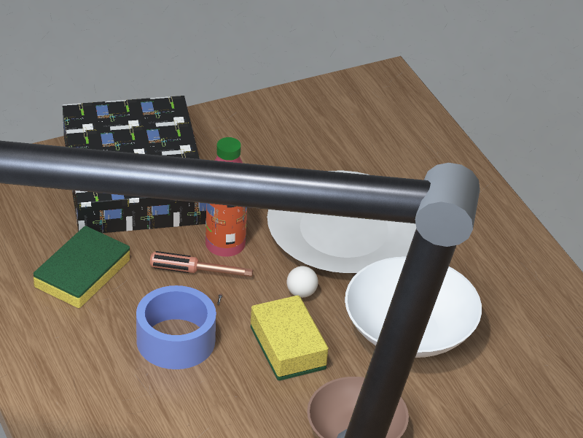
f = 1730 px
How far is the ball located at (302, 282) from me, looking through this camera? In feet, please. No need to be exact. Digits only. 7
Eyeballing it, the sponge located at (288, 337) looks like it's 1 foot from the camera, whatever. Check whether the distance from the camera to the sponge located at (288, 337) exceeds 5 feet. Yes.
